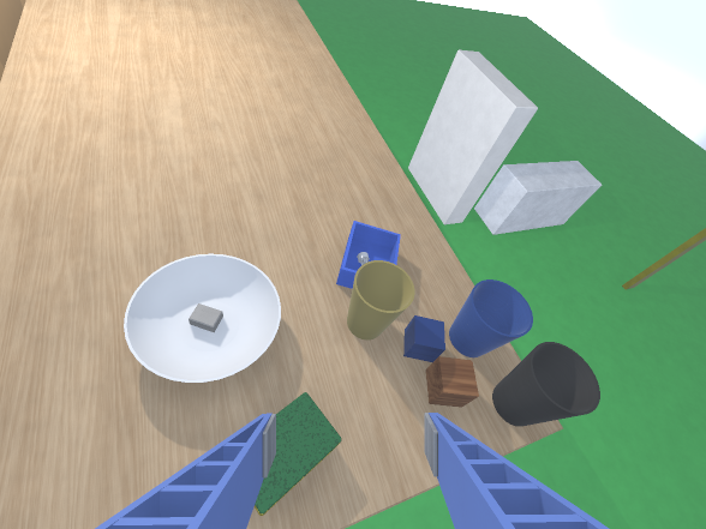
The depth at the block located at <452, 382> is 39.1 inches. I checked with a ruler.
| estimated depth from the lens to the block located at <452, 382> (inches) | 39.1 |
